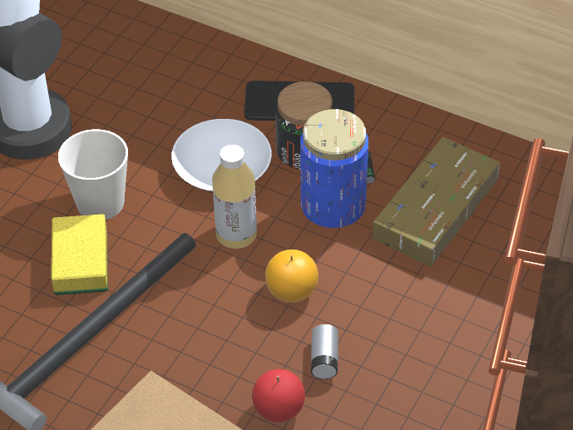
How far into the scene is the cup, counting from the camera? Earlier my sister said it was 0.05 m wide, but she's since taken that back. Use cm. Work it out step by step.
Physical size ≈ 8.2 cm
Endpoints: (63, 171), (126, 176)
Size in pixels = sqrt((126 - 63)^2 + (176 - 171)^2) = 63 px
Focal length ≈ 1580 px
Distance = focal length * physical size / size in pixels = 1580 * 8.2 / 63 = 205.7 cm
